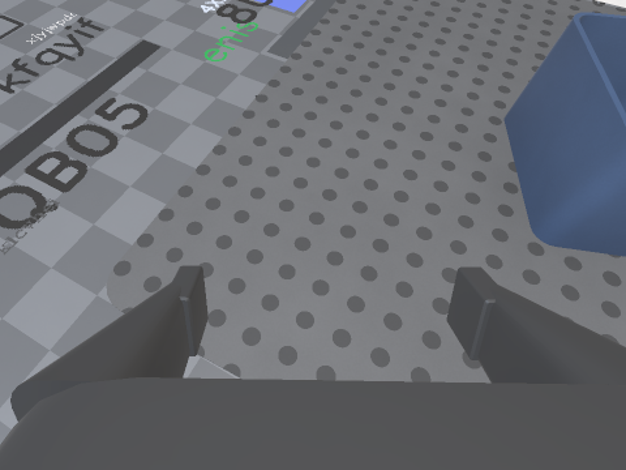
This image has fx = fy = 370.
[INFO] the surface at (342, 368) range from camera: 5.5 inches.
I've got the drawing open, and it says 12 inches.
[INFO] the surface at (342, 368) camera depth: 12 inches.
